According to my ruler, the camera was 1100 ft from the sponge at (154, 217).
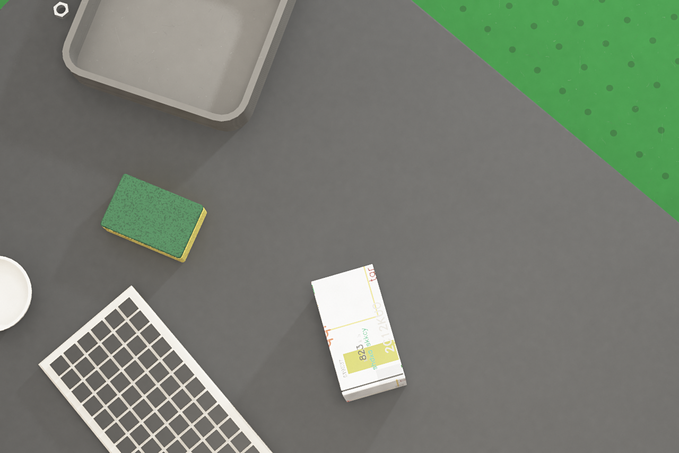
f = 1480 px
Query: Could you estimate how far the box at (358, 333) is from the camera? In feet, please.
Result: 5 ft
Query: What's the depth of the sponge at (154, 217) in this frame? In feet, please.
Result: That 1100 ft doesn't fit this picture. I'd estimate 5.2 ft.
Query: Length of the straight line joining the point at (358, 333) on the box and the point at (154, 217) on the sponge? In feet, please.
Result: 0.9 ft
